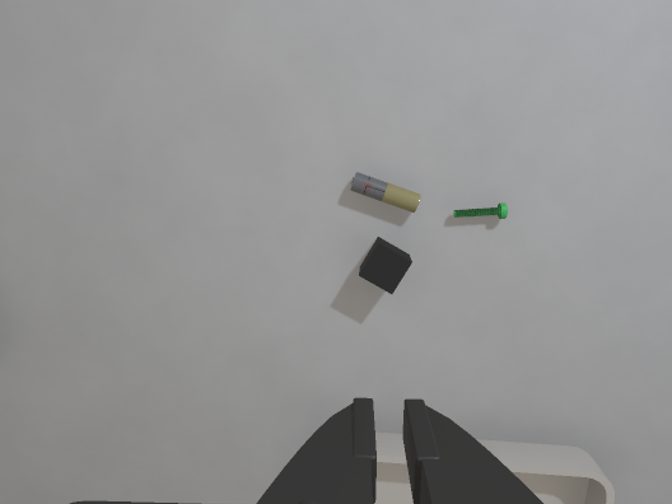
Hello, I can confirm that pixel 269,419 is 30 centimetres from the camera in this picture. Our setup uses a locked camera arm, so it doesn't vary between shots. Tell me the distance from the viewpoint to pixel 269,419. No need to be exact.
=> 30 centimetres
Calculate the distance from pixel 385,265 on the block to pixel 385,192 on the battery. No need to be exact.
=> Approx. 4 centimetres
